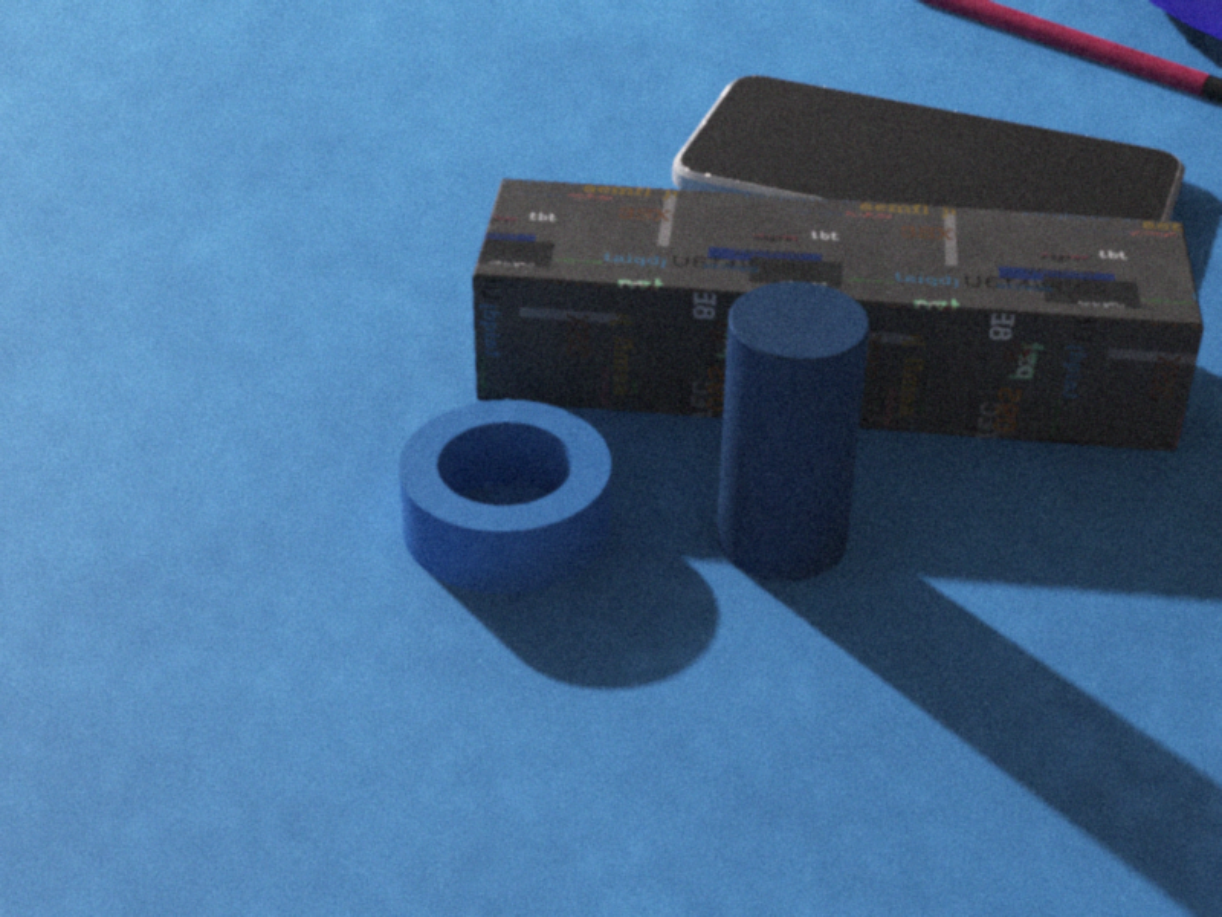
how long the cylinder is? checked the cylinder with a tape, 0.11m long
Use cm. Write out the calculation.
True size = 11.0 cm, as given
So the length is 11.0 cm.
